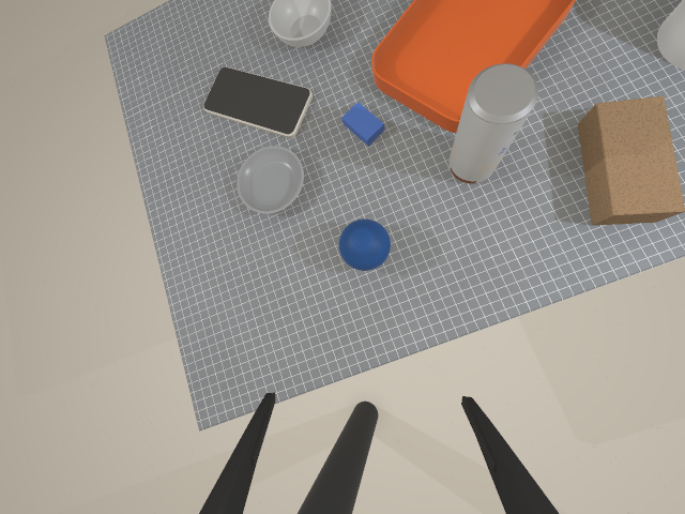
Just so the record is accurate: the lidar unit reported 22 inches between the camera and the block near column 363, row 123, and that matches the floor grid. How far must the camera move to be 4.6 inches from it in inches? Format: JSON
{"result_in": 17.4}
